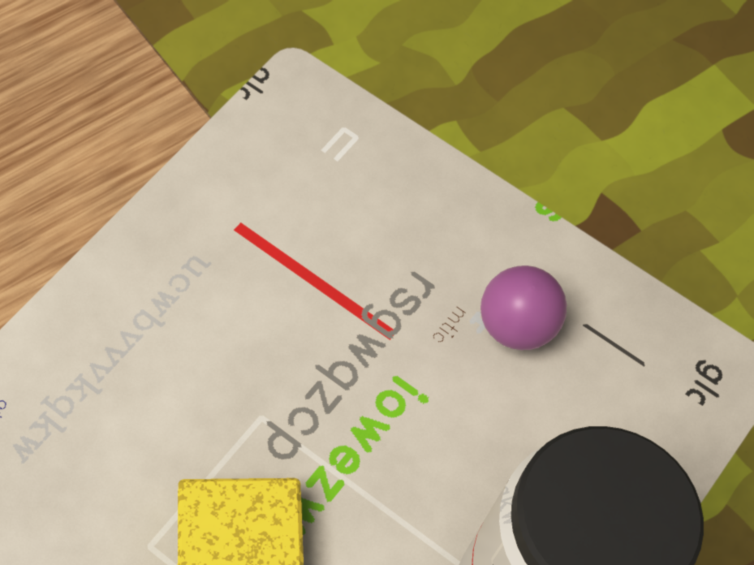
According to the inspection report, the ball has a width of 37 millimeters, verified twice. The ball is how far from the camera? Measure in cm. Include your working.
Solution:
Physical size ≈ 3.7 cm (given)
Edge pixels: (480, 307), (566, 307)
Size in the image = 566 - 480 = 86 px
Focal length ≈ 1280 px
Distance = focal length × physical size / size in the image = 1280 × 3.7 / 86 = 55.1 cm
